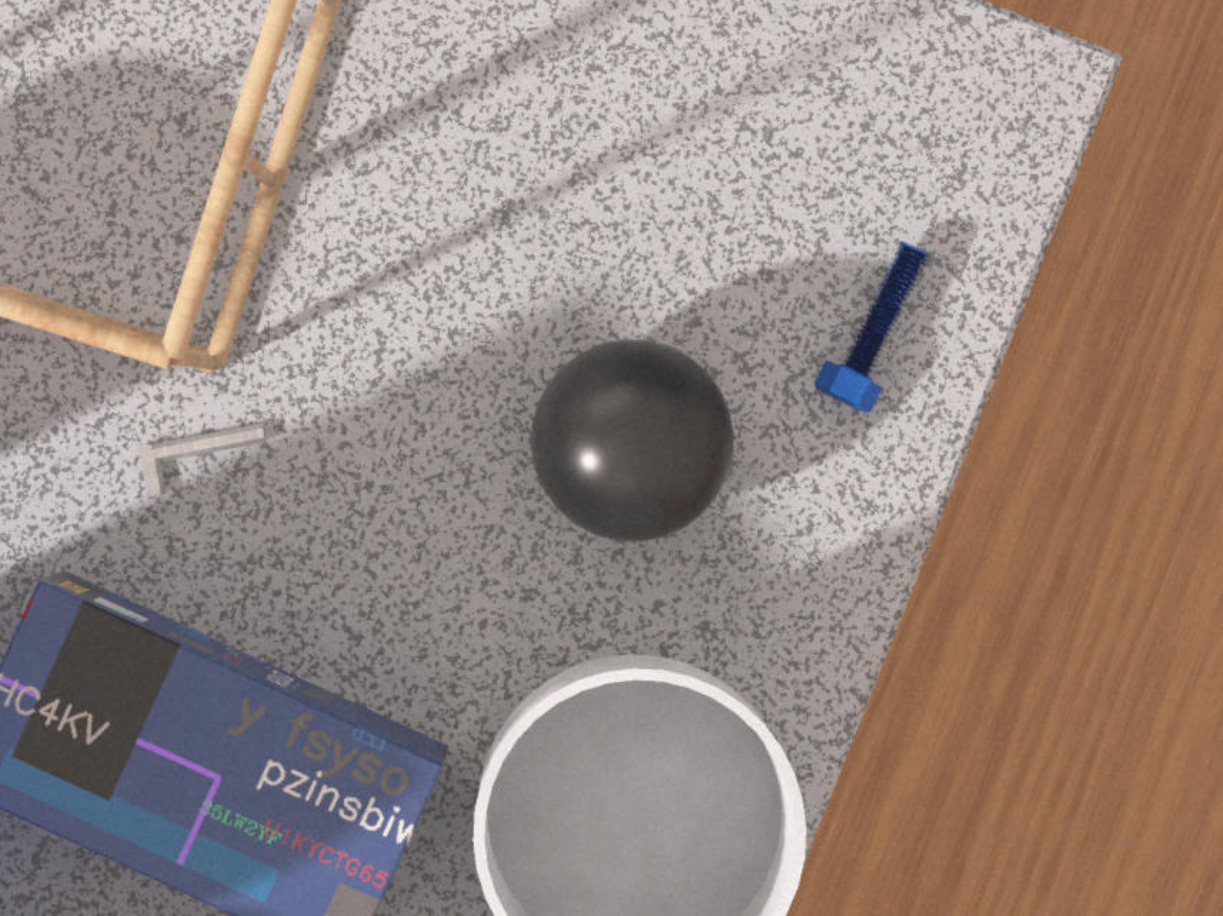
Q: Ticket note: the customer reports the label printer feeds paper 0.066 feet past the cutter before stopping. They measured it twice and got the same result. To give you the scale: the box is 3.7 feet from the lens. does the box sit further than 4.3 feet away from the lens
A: No
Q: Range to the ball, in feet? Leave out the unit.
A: 3.8
